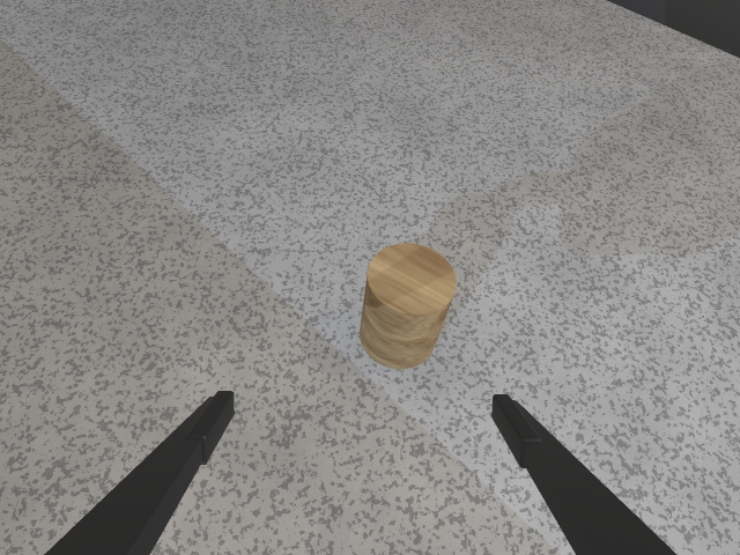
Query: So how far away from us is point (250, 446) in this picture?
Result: 23.1 centimetres
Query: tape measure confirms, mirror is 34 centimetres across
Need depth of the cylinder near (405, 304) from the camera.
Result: 22.3 centimetres
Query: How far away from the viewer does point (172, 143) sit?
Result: 35.1 centimetres
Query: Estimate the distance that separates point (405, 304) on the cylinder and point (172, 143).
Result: 22.3 centimetres
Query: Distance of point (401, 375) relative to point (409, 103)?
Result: 23.7 centimetres
